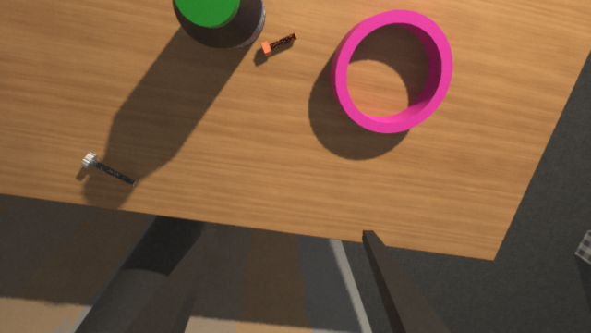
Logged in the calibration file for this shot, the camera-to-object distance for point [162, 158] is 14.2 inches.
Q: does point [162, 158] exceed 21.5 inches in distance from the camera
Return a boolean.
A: False
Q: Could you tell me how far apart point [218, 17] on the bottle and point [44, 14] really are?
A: 8.9 inches.
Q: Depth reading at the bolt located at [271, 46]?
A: 12.6 inches.
